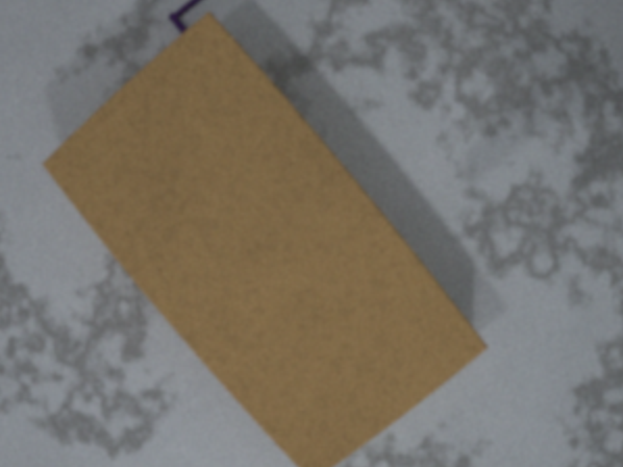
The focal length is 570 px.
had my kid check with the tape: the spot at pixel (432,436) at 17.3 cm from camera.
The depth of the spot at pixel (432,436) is 17.3 cm.
